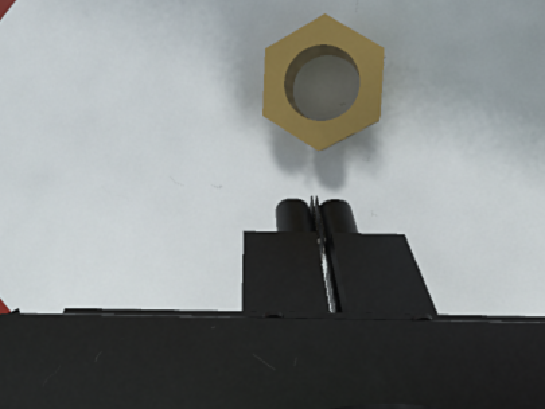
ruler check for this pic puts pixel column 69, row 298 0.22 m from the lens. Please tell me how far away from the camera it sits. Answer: 0.22 m
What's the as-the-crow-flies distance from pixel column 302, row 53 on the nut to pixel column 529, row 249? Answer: 0.106 m
